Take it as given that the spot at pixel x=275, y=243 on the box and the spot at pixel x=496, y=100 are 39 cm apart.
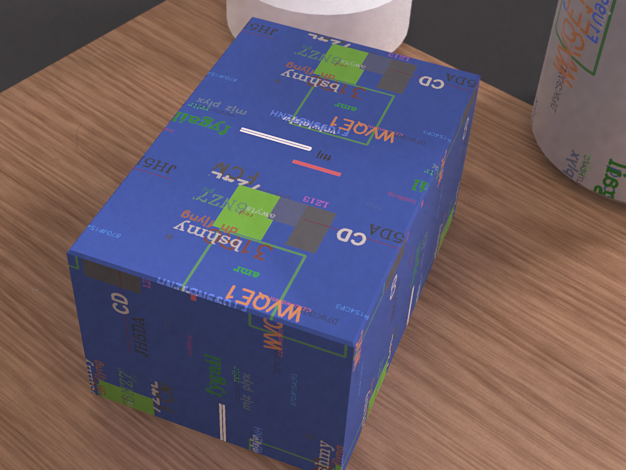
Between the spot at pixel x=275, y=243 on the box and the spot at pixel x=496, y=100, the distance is 39 cm.
